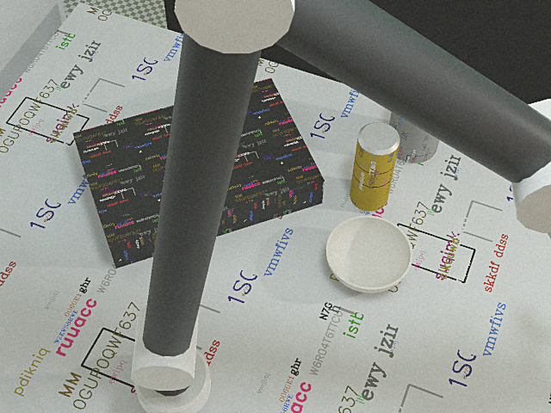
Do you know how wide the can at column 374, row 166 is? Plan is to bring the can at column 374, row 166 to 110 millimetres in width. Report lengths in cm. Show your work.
Distance from the camera ~ 109.9 cm
Edges: (354, 163), (394, 170)
Size in pixels = sqrt((394 - 354)**2 + (170 - 163)**2) = 41 px
Focal length ~ 850 px
Physical size = distance from the camera * size in pixels / focal length = 109.9 * 41 / 850 = 5.3 cm
